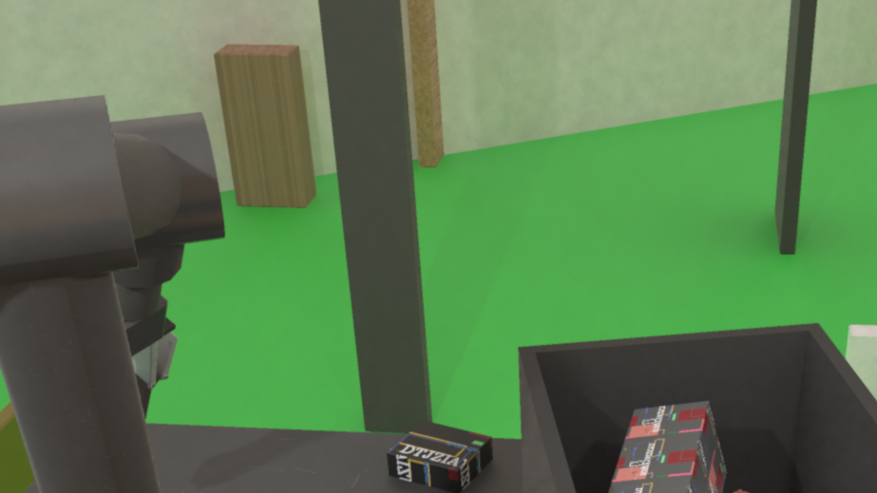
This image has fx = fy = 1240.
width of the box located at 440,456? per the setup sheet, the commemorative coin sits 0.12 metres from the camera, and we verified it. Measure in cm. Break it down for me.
Depth ≈ 126.6 cm
Edge pixels: (396, 445), (484, 467)
Apparent size = √((484 - 396)² + (467 - 445)²) = 91 px
True size = depth × apparent size / focal length = 126.6 × 91 / 1240 = 9.3 cm
